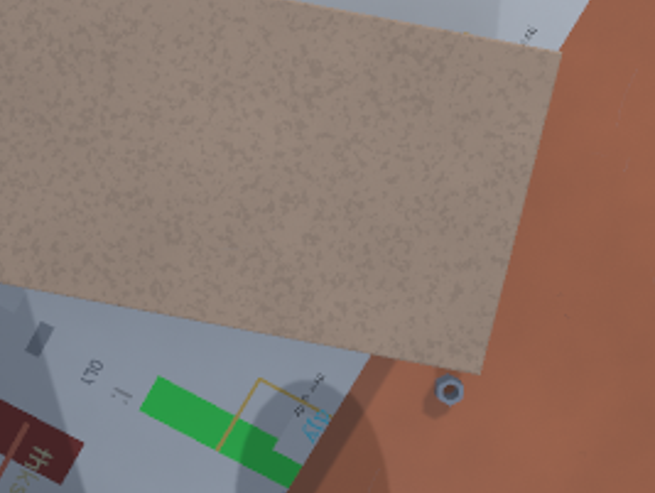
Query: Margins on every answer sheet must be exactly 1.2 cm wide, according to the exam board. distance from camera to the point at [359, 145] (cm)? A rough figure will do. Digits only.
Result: 26
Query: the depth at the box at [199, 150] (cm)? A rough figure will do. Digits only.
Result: 25
